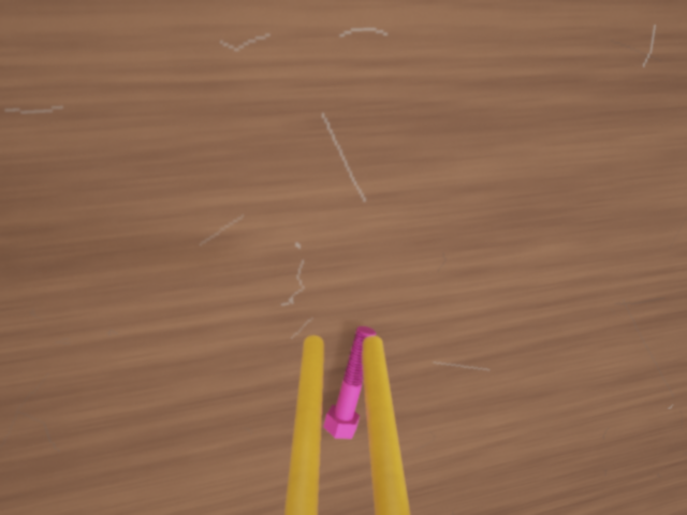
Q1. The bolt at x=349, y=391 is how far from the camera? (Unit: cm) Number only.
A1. 17.5

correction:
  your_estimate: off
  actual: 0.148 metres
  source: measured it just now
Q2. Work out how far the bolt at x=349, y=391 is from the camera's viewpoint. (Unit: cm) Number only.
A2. 14.8

